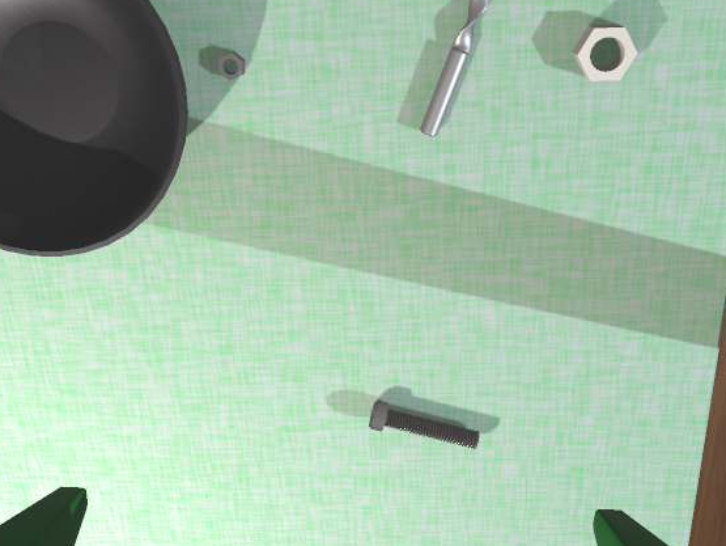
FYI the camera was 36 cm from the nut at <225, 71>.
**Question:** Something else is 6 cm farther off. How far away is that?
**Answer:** 42 cm

